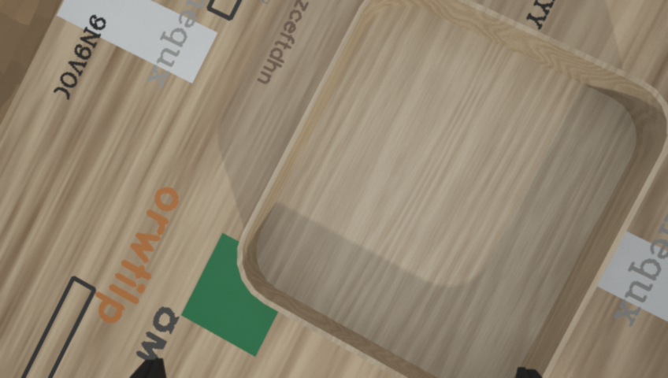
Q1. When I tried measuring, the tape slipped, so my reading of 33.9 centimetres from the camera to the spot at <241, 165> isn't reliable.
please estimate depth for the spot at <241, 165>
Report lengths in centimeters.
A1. 26.9

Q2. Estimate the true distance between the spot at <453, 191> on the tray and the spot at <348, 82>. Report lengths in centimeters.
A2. 8.2

